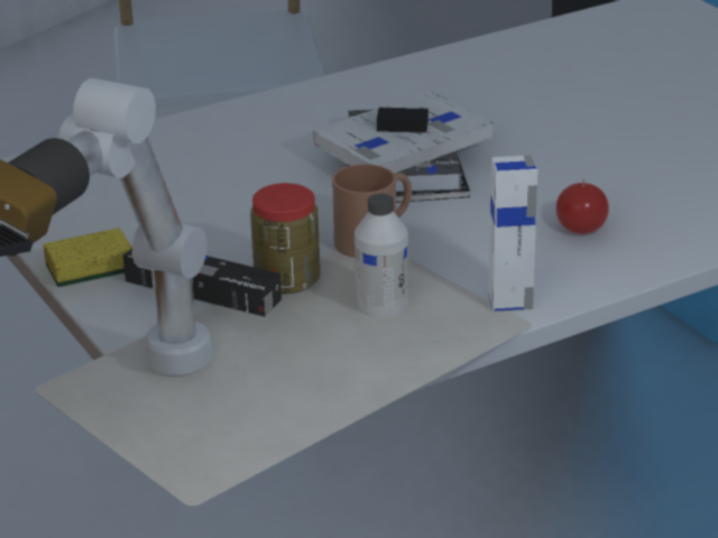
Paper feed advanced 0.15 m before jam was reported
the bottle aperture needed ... 0.06 m.
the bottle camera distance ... 2.05 m.
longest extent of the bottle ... 0.15 m.
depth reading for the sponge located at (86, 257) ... 2.17 m.
